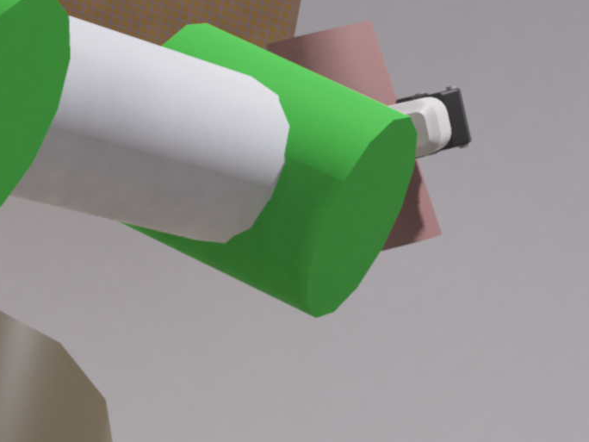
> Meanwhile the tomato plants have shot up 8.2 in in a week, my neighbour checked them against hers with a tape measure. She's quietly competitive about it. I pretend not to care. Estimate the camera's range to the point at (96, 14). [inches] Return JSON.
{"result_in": 119.7}
